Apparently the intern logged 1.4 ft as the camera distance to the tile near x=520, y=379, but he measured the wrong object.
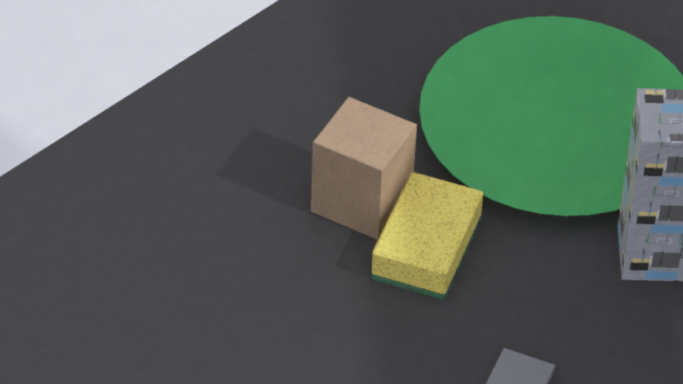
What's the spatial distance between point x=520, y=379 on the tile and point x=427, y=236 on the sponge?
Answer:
Looks like 0.5 ft.
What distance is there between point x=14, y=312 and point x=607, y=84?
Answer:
About 1.9 ft, straight-line.
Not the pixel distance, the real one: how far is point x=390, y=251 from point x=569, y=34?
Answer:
Straight line: 1.1 ft.
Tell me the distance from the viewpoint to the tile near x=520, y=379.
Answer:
Looks like 8.1 ft.
